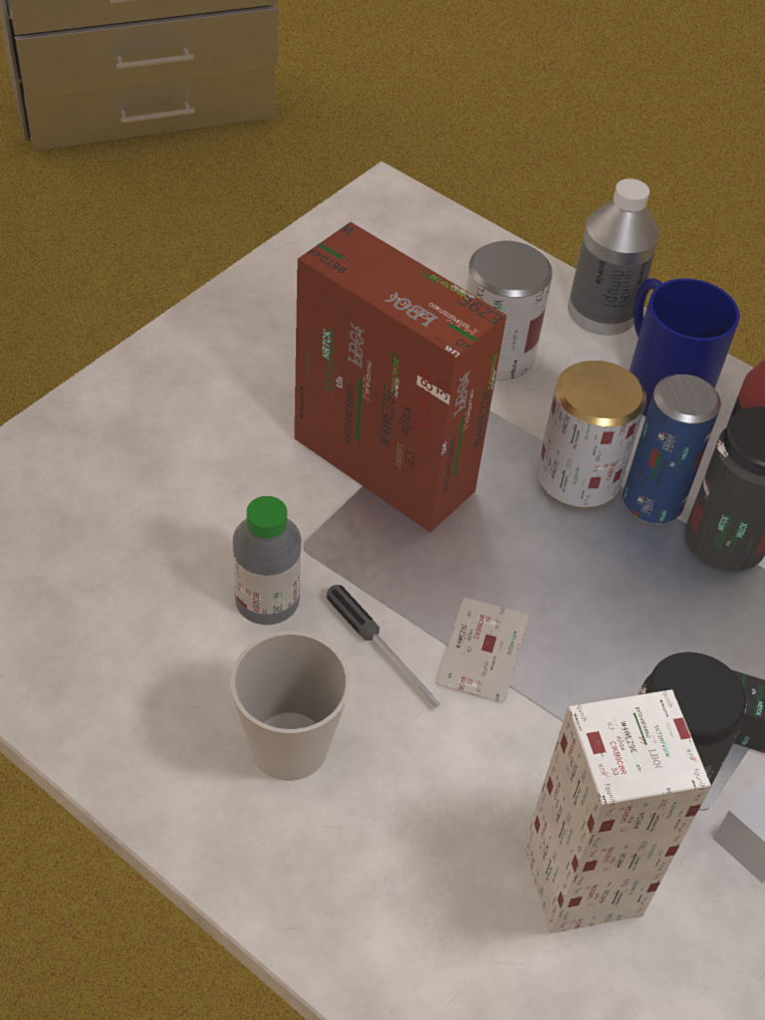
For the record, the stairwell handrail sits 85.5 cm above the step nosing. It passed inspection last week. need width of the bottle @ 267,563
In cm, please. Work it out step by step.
Distance from the camera ≈ 102.5 cm
Opposite edges: (233, 560), (300, 560)
Apparent span = 300 − 233 = 67 px
Focal length ≈ 1360 px
True span = distance from the camera × apparent span / focal length = 102.5 × 67 / 1360 = 5.0 cm
